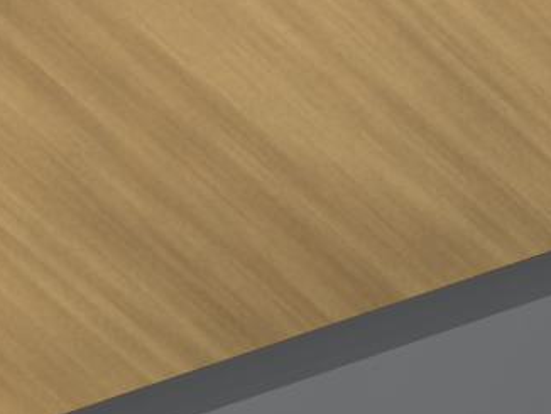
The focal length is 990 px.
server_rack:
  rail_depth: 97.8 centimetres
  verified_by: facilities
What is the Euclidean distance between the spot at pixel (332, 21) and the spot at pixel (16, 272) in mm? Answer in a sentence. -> From the spot at pixel (332, 21) to the spot at pixel (16, 272) it is 55 mm.
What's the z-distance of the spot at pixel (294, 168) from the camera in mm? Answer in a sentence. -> The distance from the camera to the spot at pixel (294, 168) is 136 mm.
